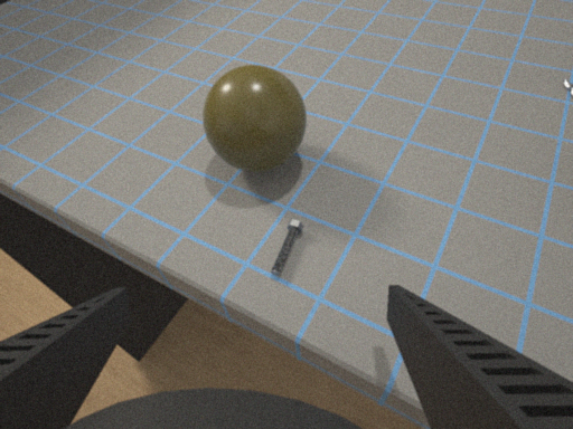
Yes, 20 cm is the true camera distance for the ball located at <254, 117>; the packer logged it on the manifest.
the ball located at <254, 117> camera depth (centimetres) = 20
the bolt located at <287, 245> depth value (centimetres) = 20
